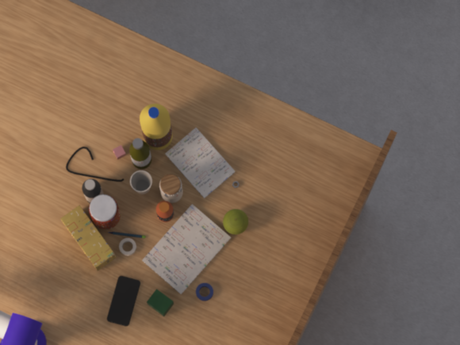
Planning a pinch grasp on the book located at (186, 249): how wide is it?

~0.15 m

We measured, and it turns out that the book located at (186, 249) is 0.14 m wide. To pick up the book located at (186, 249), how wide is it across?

0.14 m

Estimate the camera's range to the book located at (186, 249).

~4.52 m

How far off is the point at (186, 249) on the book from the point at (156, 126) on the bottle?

~0.37 m

